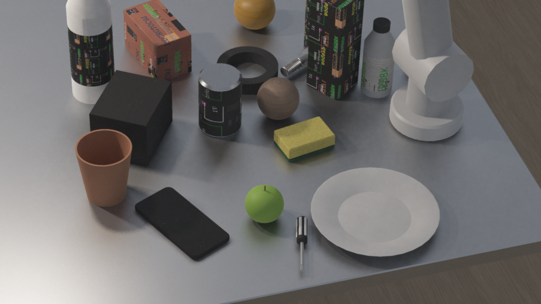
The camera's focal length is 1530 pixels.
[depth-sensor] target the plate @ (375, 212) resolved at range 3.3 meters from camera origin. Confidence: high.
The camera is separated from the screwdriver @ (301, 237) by 3.2 meters.
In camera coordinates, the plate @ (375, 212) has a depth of 3.3 meters.
